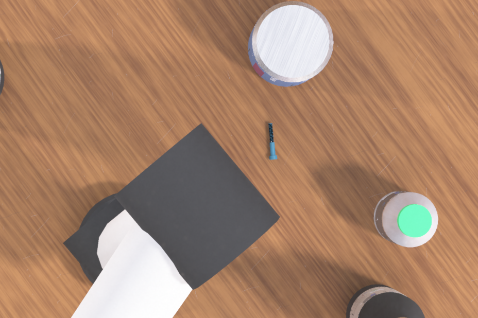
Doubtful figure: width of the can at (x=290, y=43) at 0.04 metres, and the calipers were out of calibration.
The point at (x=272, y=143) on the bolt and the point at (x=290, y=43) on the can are 0.14 metres apart.
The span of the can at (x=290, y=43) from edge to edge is 0.07 metres.
